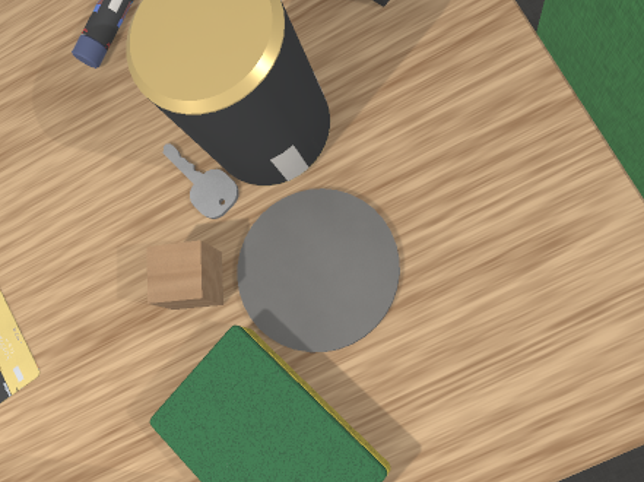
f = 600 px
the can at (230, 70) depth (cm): 26
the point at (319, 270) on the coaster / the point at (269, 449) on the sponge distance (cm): 10
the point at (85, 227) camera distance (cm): 38
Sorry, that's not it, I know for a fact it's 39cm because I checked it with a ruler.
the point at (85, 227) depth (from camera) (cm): 39
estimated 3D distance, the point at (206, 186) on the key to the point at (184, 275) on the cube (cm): 7
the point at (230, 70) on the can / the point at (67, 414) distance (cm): 24
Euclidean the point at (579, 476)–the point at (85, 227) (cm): 105
